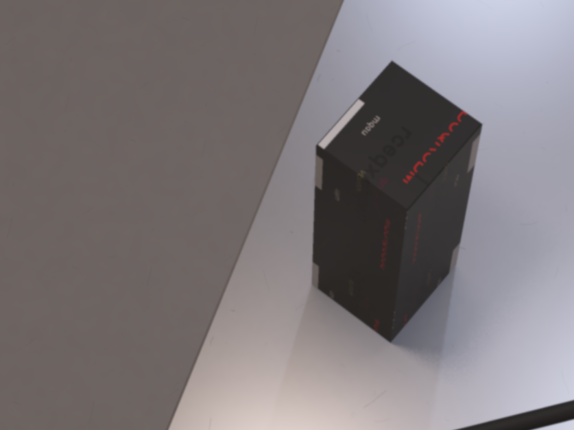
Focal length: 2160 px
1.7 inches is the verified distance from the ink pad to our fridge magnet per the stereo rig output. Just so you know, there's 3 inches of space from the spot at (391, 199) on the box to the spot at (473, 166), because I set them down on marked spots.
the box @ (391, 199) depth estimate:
41 inches.
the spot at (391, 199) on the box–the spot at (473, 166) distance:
3 inches.
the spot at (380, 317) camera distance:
47 inches.
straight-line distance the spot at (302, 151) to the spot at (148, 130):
32 inches.
